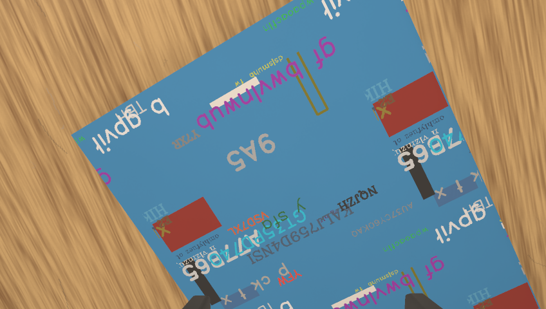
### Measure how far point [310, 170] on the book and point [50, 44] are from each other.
126 mm

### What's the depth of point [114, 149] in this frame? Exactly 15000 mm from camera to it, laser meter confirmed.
It looks closer to 151 mm, so I'd double-check that 15000 mm.

